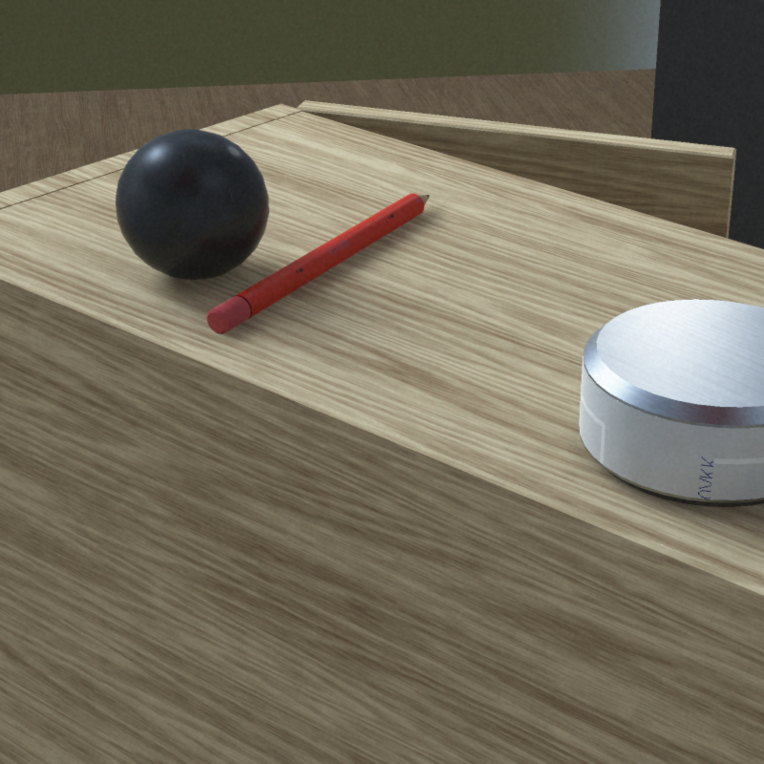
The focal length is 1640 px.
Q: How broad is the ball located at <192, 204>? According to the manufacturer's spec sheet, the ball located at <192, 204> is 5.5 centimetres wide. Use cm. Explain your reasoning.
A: Physical size: about 5.5 cm (from the question)
So the width is 5.5 cm.
